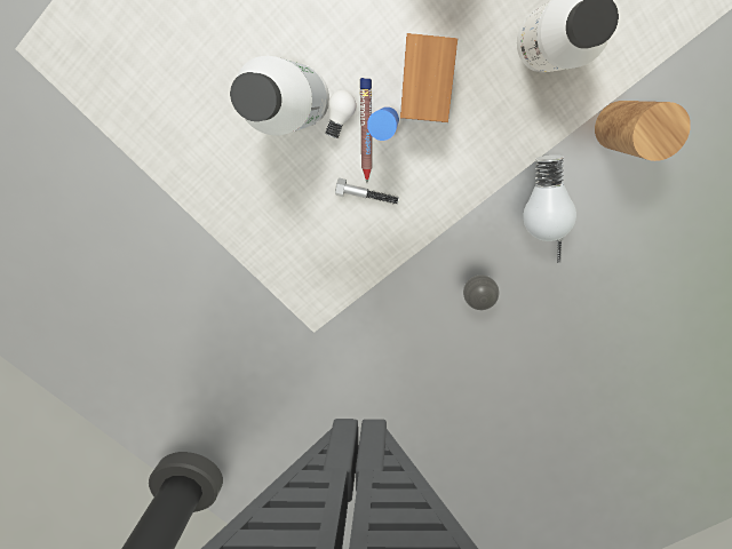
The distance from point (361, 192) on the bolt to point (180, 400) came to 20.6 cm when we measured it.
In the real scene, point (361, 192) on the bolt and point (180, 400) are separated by 20.6 cm, point to point.
